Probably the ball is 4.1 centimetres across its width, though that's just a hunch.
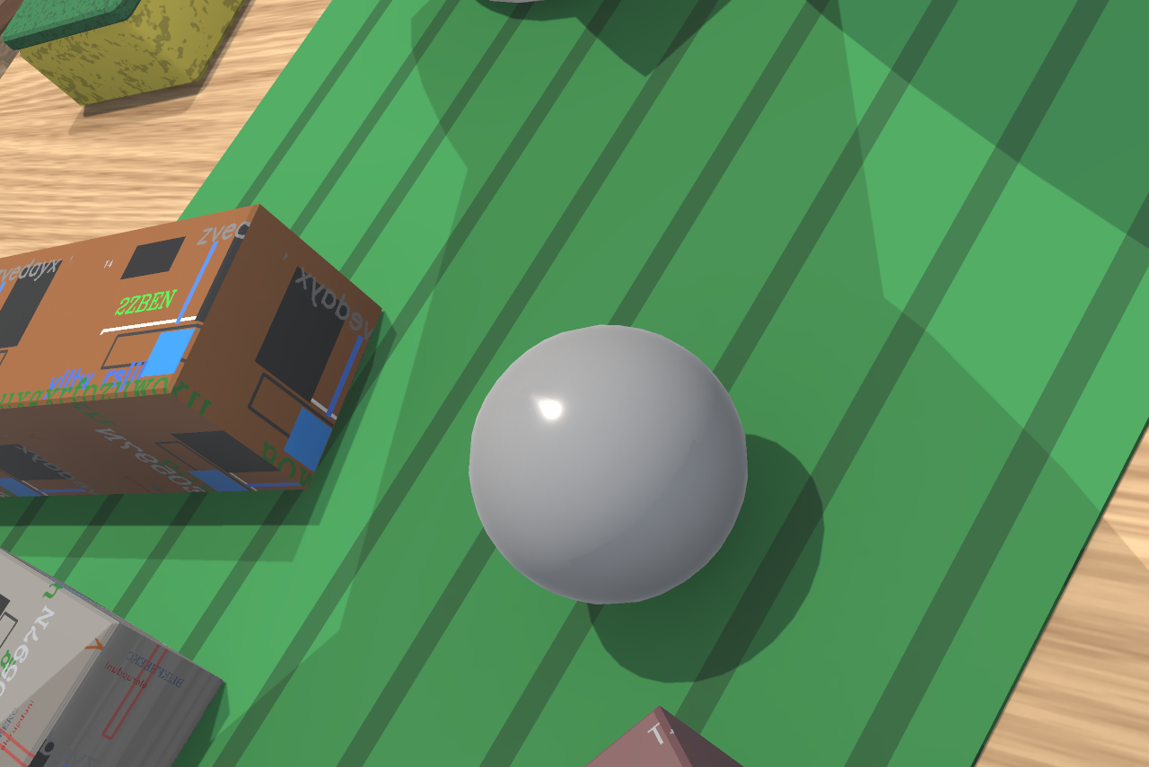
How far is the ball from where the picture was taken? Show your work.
Real size ≈ 4.1 cm
Edges: (469, 464), (747, 464)
Size in the image = 747 - 469 = 278 px
Focal length ≈ 1530 px
Distance = focal length × real size / size in the image = 1530 × 4.1 / 278 = 22.6 cm
